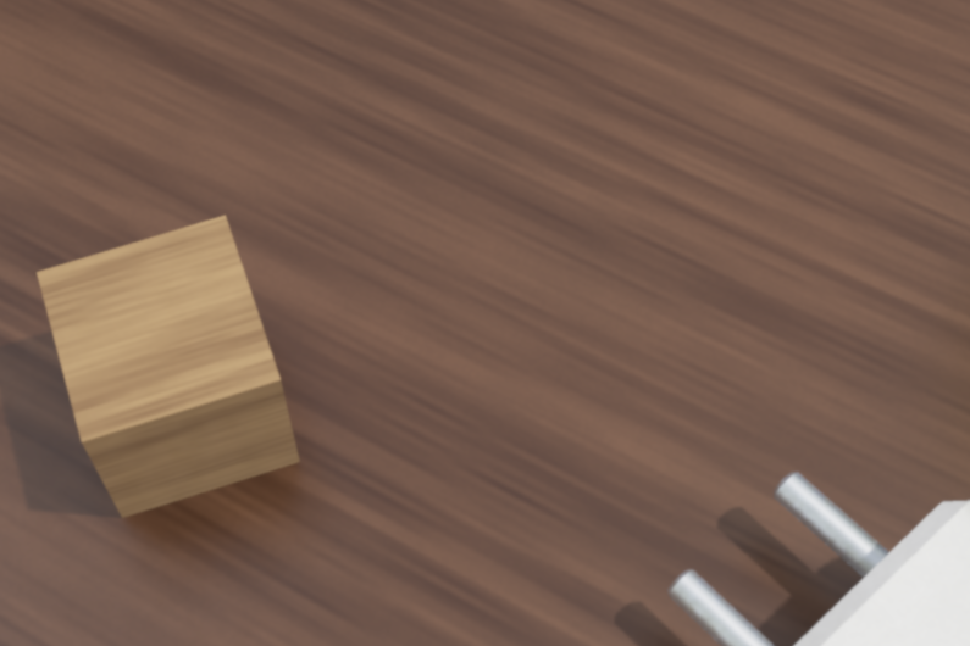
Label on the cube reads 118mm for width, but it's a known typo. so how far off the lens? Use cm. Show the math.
Physical size ~ 2.5 cm
Edge pixels: (70, 397), (266, 337)
Size in the image = sqrt((266 - 70)**2 + (397 - 337)**2) = 205 px
Focal length ~ 1540 px
Depth = focal length * physical size / size in the image = 1540 * 2.5 / 205 = 18.8 cm
